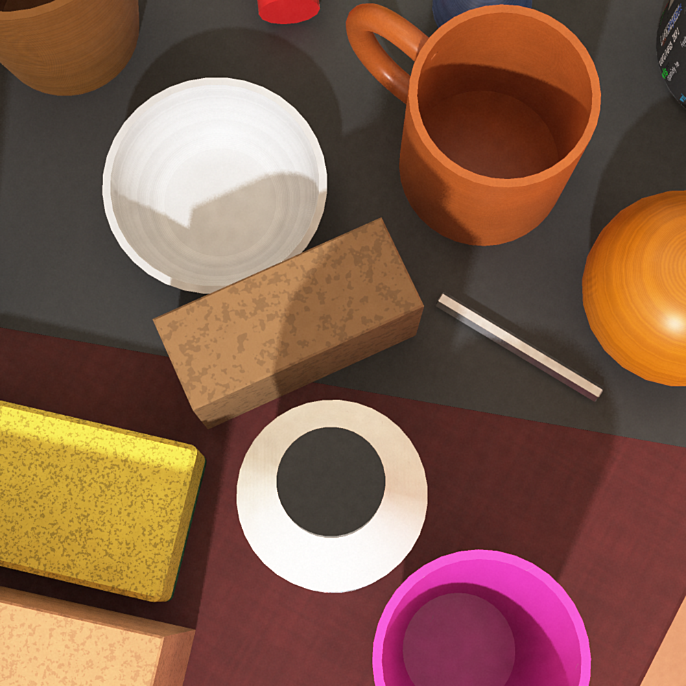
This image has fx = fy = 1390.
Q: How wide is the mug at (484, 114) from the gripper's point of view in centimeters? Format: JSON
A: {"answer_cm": 7.3}
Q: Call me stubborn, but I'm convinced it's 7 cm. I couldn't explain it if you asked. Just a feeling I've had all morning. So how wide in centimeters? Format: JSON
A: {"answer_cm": 7.3}
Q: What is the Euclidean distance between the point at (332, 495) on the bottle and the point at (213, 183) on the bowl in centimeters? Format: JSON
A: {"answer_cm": 21.5}
